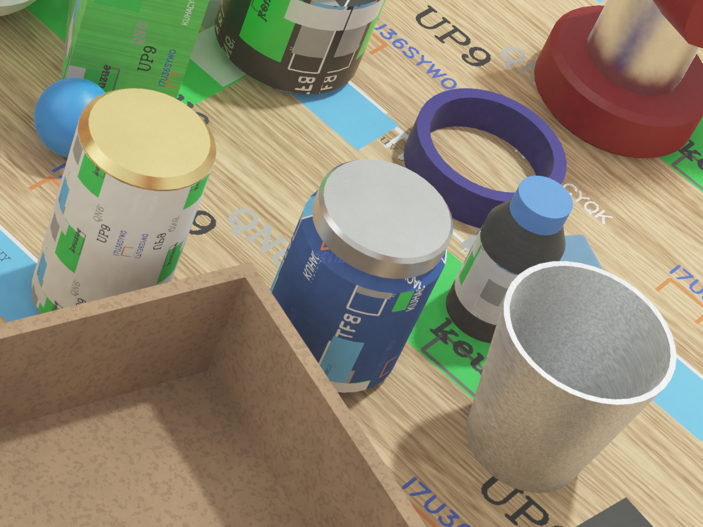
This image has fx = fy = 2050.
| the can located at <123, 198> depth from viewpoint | 94 cm |
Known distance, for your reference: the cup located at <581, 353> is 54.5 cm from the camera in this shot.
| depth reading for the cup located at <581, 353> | 54.5 cm |
